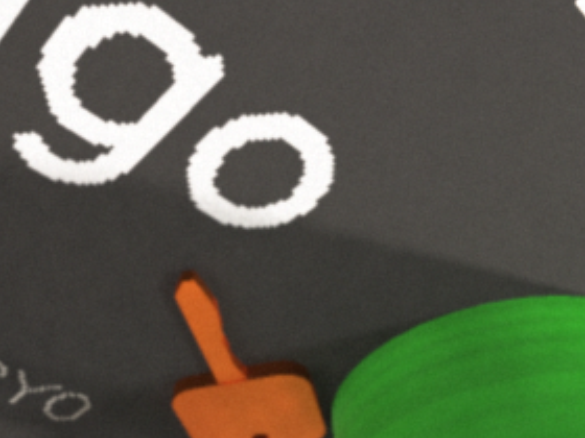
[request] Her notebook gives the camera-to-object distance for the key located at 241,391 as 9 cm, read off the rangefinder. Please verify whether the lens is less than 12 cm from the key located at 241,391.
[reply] yes
